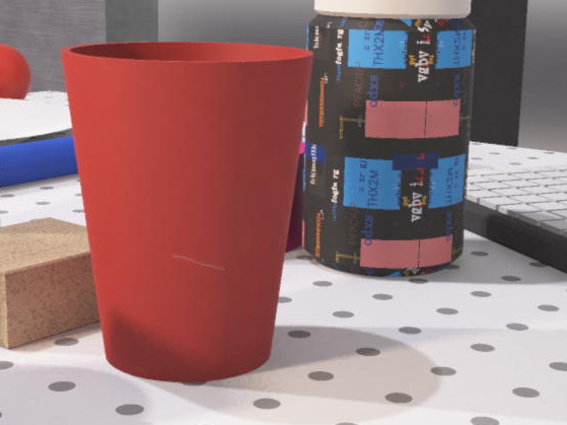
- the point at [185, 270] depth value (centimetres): 35.8
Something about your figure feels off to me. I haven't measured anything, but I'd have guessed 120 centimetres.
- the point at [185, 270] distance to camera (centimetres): 35.8
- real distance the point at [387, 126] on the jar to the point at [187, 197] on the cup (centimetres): 15.6
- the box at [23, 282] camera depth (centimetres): 40
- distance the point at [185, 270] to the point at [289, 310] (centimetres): 10.2
